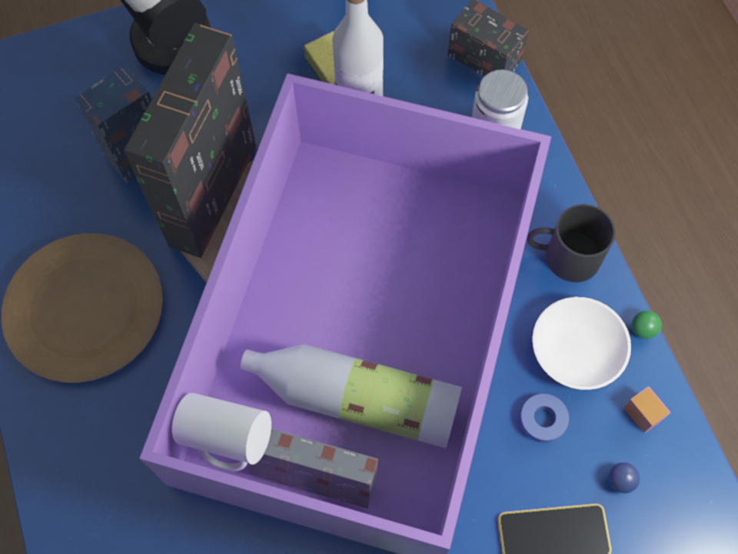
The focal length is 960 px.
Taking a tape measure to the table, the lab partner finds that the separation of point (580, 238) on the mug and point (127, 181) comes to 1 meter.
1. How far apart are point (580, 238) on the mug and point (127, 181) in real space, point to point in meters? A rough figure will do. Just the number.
1
